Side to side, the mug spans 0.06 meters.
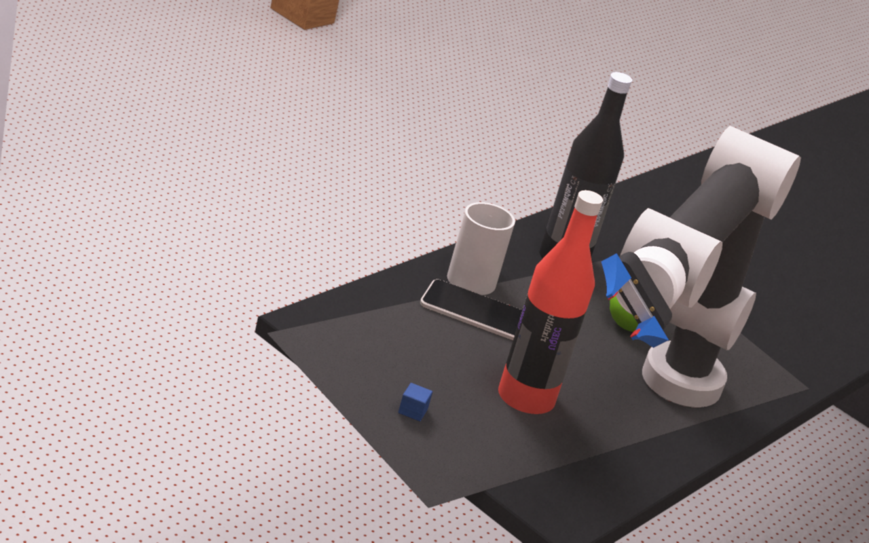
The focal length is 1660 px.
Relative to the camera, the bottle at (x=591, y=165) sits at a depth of 2.06 meters.
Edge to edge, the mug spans 0.06 meters.
